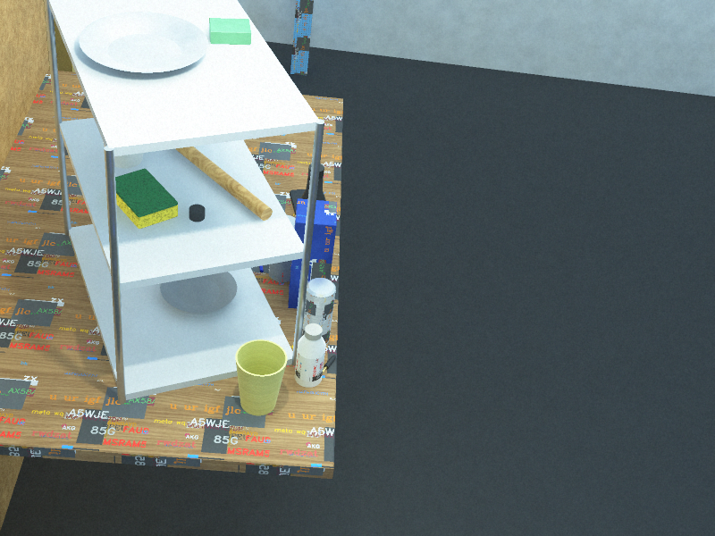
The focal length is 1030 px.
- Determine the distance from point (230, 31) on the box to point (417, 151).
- 7.7 feet.
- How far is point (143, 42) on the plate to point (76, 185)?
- 2.1 feet.
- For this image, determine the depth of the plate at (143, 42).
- 5.4 feet.
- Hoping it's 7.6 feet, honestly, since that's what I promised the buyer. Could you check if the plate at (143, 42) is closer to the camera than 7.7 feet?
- Yes.
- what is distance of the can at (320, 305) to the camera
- 6 feet.
